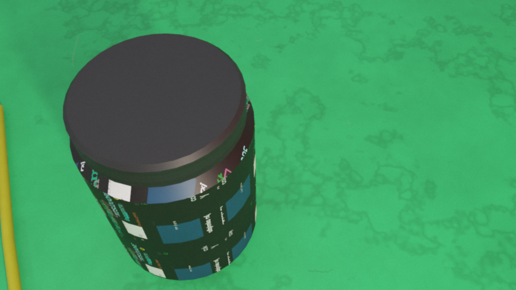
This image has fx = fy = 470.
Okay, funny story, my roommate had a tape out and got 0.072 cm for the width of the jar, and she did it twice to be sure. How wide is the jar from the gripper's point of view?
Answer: It looks closer to 0.072 metres, so I'd double-check that 0.072 cm.
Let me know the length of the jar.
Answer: 0.129 metres
